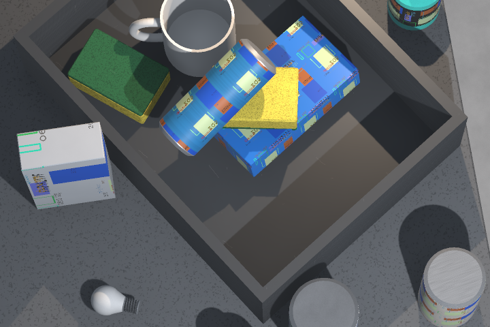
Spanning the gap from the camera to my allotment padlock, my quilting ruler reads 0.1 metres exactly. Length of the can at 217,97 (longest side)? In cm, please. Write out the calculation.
Depth ≈ 263.7 cm
Edge pixels: (172, 143), (262, 52)
Size in pixels = √((262 − 172)² + (143 − 52)²) = 128 px
Focal length ≈ 2470 px
Actual size = depth × size in pixels / focal length = 263.7 × 128 / 2470 = 13.7 cm
